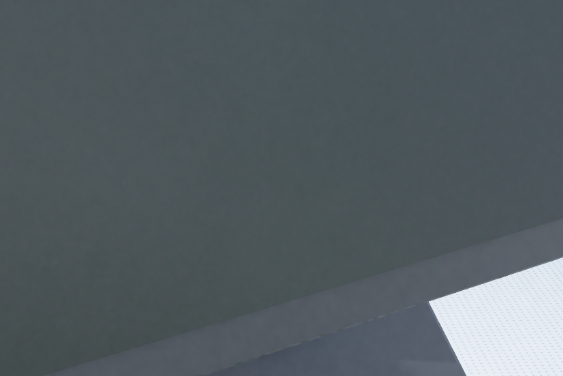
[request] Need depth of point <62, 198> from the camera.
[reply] 277mm.
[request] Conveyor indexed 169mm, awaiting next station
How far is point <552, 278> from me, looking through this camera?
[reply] 2403mm.
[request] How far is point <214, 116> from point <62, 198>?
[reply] 37mm.
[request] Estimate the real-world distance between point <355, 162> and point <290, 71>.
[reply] 31mm.
